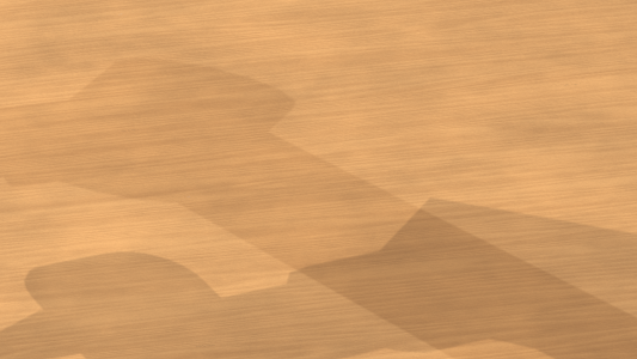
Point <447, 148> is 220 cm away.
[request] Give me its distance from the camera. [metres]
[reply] 2.2 metres
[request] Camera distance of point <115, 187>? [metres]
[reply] 2.16 metres
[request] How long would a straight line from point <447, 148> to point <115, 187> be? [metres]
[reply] 0.22 metres
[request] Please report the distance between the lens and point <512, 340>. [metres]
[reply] 1.97 metres
